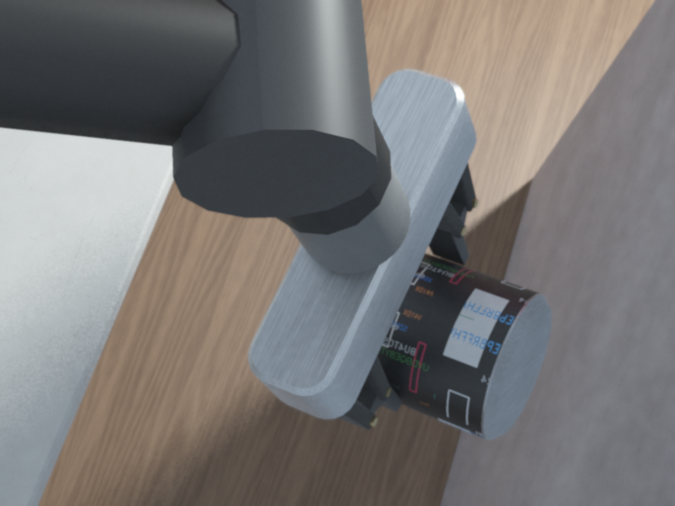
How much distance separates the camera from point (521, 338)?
0.589 metres

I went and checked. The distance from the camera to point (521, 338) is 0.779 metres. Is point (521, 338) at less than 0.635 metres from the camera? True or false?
false

